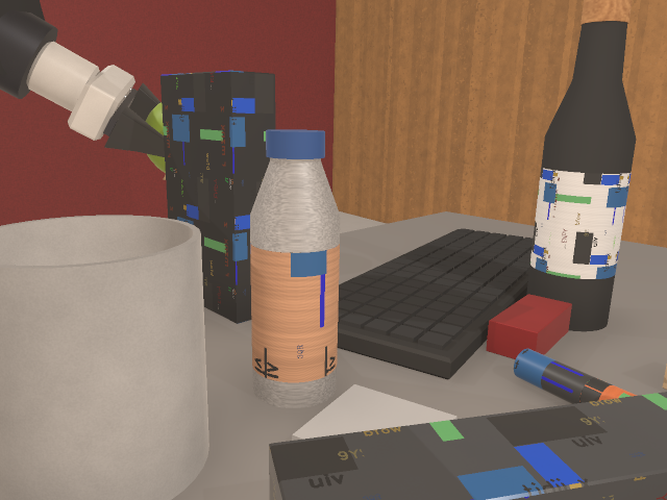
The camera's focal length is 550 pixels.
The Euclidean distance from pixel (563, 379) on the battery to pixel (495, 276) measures 0.19 m.
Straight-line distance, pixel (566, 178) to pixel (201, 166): 0.26 m.
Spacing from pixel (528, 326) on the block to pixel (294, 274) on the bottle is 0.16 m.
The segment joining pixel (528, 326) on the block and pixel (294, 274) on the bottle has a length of 0.16 m.
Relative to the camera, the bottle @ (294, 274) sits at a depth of 0.259 m.
